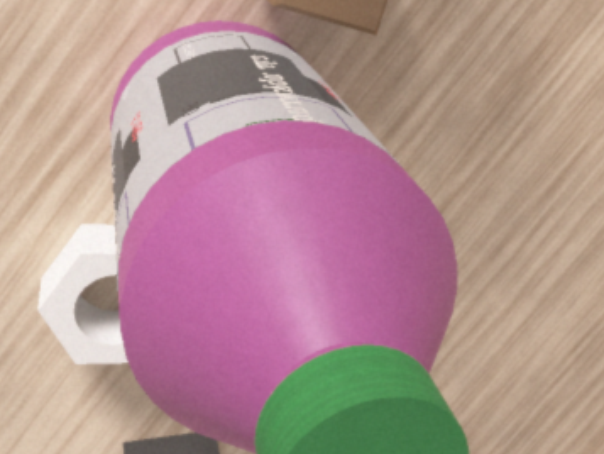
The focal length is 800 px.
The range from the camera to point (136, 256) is 14.5 cm.
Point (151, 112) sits 19 cm from the camera.
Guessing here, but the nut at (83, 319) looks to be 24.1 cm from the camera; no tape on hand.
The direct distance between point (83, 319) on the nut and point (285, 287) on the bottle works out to 14.7 cm.
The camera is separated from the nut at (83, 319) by 26 cm.
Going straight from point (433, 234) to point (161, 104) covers 7.5 cm.
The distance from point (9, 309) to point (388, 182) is 16.5 cm.
